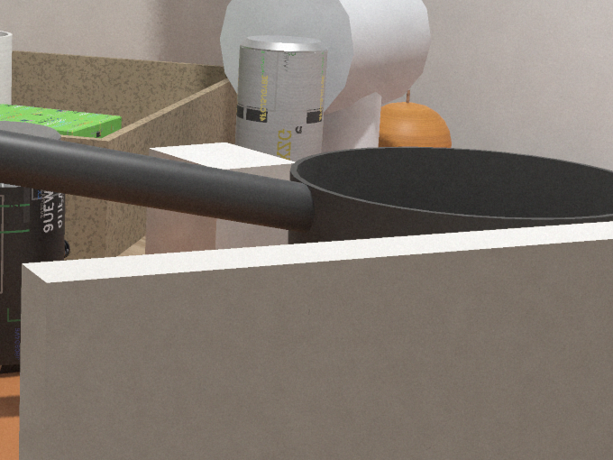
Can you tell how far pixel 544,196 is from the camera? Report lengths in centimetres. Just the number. 77
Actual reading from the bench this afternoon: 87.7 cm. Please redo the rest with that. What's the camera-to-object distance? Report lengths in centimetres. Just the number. 87.7
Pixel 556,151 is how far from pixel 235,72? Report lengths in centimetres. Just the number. 52.5
